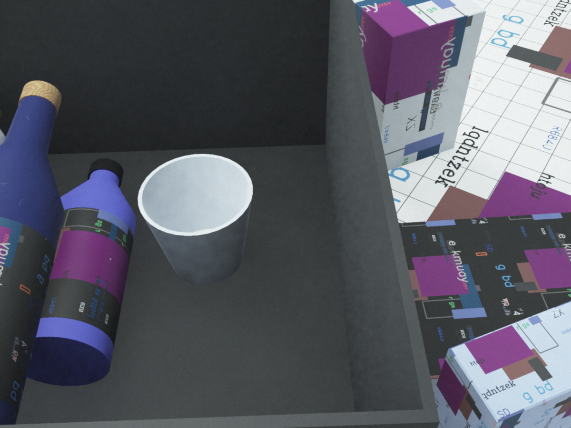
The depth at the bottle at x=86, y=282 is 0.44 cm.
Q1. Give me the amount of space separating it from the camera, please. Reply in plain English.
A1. Roughly 0.442 m. The 0.44 cm figure must have the wrong number or unit.

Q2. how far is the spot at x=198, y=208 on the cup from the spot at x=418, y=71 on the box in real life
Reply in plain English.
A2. My estimate is 0.227 m.

